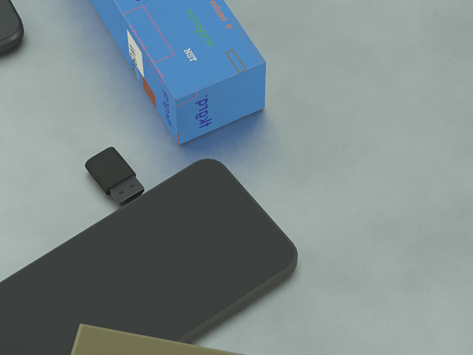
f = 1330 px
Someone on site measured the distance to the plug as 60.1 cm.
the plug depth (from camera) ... 60.1 cm.
